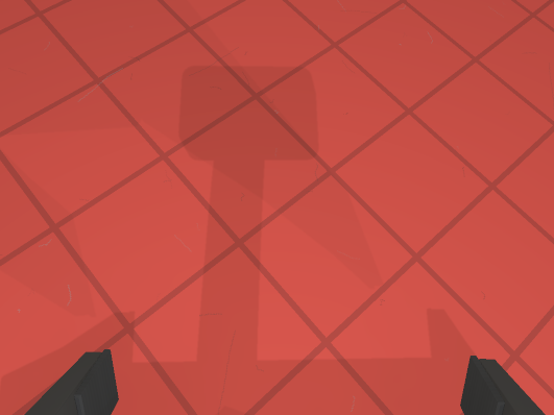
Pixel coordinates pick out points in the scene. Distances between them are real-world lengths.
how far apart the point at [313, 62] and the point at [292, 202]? 0.07 m
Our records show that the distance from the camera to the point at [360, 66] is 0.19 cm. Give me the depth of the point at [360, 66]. That 0.19 cm doesn't fit this picture. I'd estimate 0.19 m.
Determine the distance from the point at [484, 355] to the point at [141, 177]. 0.14 m
